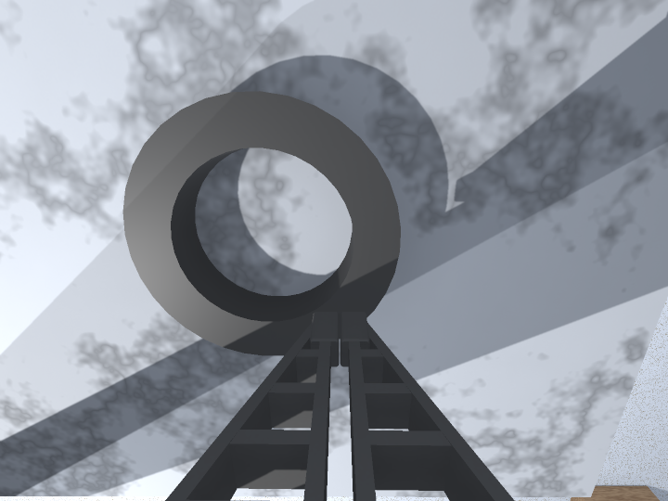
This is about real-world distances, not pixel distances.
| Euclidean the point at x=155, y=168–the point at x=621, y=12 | 19 centimeters. |
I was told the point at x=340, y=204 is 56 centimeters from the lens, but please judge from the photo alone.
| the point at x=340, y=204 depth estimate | 15 centimeters. |
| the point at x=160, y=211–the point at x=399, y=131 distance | 11 centimeters. |
